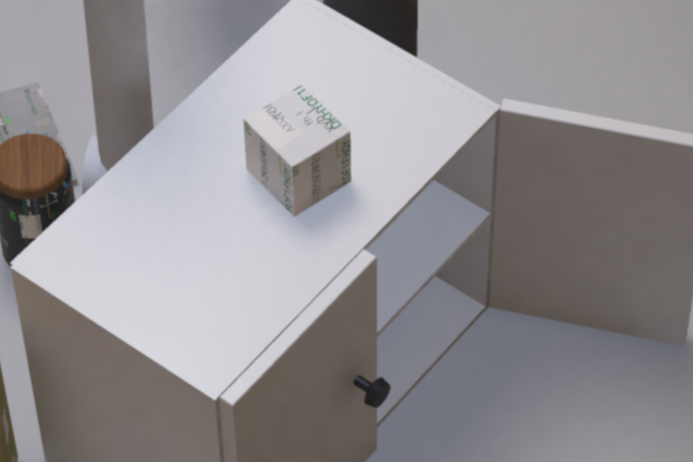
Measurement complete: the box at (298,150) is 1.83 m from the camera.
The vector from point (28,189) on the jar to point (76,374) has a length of 0.21 m.
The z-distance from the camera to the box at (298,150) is 1.83 m.
